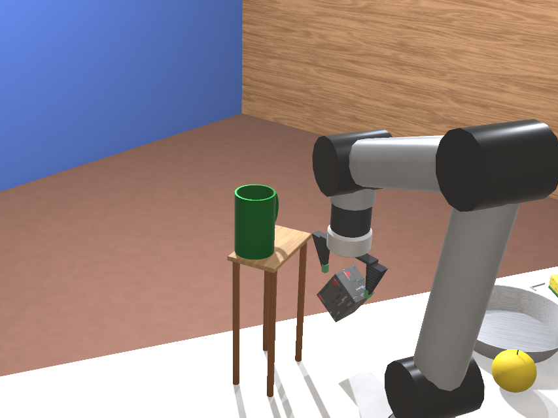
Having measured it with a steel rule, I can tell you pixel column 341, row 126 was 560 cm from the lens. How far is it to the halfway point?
280 cm

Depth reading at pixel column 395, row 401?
123 cm

